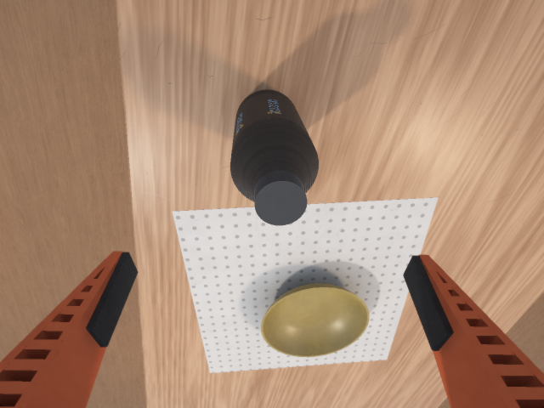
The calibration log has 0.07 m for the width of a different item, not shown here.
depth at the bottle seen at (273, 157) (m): 0.18
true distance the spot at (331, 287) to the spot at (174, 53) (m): 0.31
